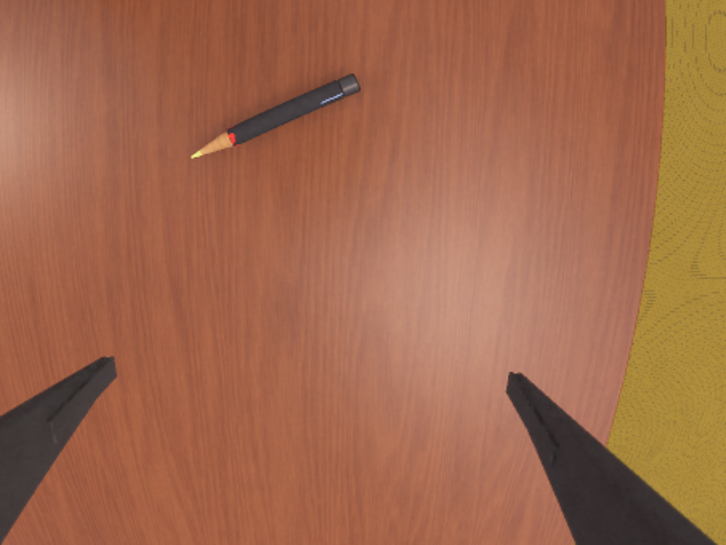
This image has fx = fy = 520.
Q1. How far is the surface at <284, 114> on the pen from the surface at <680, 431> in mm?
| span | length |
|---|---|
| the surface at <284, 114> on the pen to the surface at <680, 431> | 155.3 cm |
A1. 1553 mm

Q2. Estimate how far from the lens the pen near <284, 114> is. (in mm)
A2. around 248 mm

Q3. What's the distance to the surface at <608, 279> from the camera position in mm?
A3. around 291 mm

